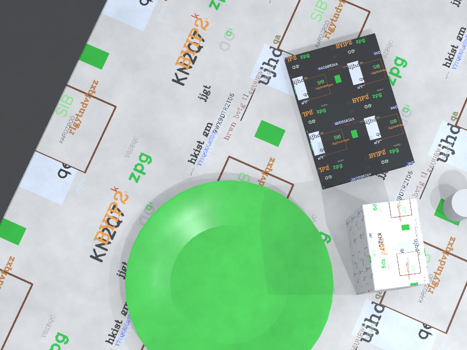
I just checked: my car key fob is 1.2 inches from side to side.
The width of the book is 4.7 inches.
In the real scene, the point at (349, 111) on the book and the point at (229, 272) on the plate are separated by 9.9 inches, point to point.
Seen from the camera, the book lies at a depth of 52.6 inches.
